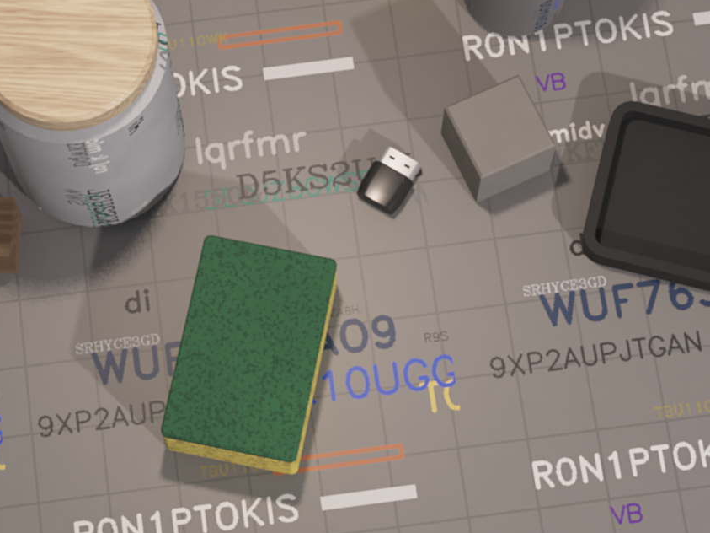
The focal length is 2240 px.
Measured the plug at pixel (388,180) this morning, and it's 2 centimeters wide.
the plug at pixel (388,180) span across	2 centimeters.
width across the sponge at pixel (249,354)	6 centimeters.
